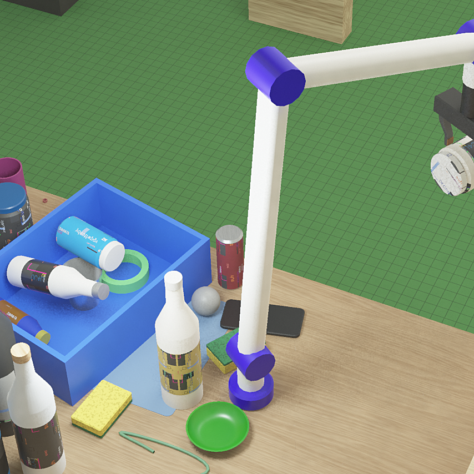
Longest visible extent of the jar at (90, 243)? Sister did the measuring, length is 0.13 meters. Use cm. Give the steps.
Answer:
Actual size = 13.0 cm (given)
So the length is 13.0 cm.
